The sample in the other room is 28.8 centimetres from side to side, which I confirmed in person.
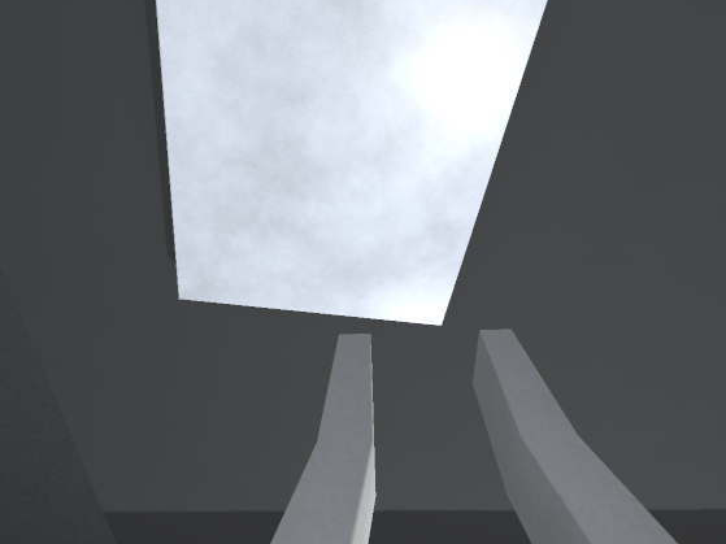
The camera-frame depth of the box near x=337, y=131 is 28.2 centimetres.
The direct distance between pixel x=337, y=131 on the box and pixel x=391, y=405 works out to 29.9 centimetres.
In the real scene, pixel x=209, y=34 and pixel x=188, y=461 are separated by 44.4 centimetres, point to point.
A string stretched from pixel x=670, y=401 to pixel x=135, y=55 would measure 61 centimetres.
